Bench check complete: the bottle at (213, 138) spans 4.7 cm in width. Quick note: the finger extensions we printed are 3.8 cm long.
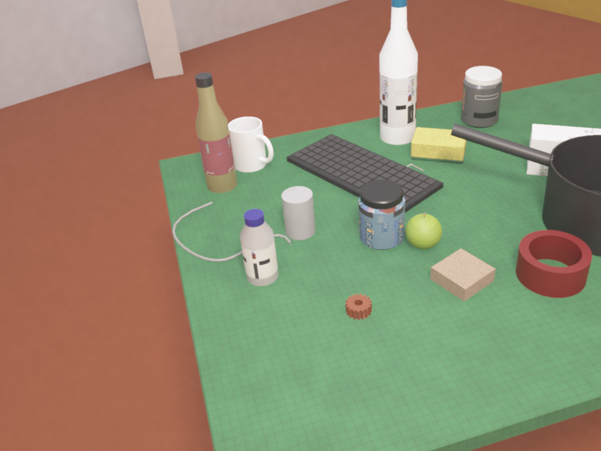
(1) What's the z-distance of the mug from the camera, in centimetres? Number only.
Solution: 100.4
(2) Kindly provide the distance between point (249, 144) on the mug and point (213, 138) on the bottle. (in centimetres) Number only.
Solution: 8.5
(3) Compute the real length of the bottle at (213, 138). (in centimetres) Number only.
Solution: 18.9
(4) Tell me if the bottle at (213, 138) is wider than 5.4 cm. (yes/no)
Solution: No
